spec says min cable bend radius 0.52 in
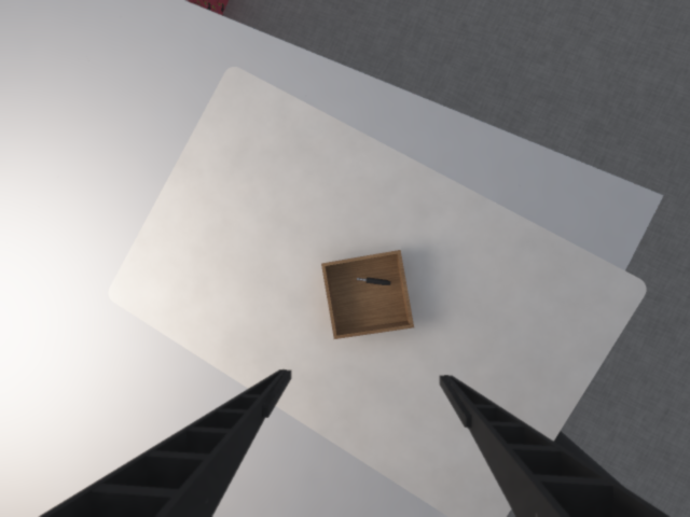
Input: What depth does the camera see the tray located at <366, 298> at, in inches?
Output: 14.1
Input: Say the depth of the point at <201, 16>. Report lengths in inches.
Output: 15.2
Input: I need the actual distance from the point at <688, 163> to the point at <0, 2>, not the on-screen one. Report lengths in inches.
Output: 73.6
